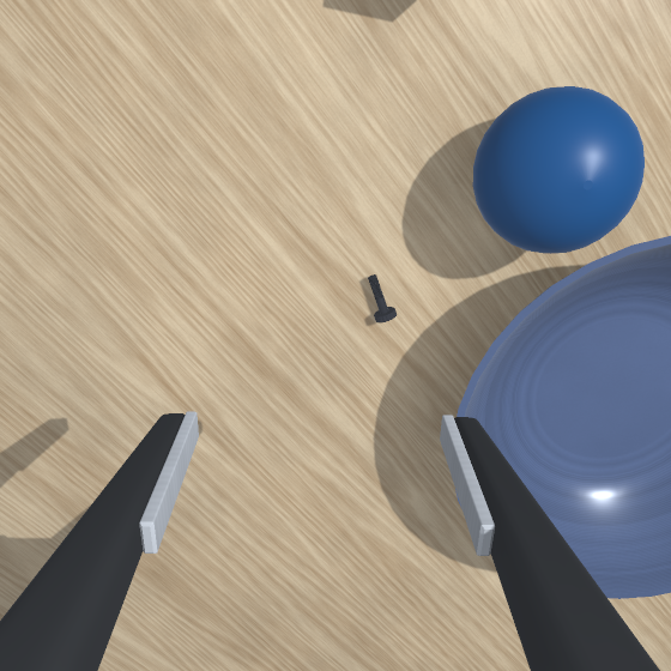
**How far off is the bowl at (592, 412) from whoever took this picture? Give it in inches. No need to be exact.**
The camera is 11 in from the bowl at (592, 412).

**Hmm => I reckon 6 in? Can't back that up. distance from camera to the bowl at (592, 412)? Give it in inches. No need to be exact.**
11 in.

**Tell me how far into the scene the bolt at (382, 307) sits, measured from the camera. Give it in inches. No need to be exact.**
10 in, roughly.

